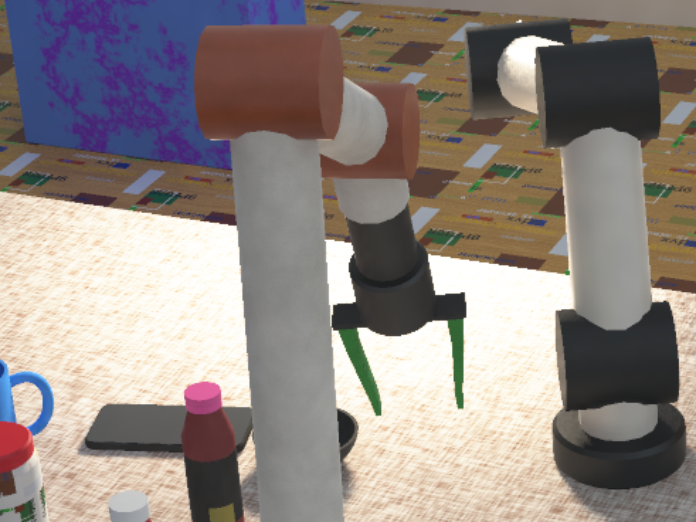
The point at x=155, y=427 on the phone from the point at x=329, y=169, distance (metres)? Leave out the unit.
0.48
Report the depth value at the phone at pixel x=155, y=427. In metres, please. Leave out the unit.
2.11
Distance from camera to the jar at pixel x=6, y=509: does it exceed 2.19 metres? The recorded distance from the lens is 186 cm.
No.
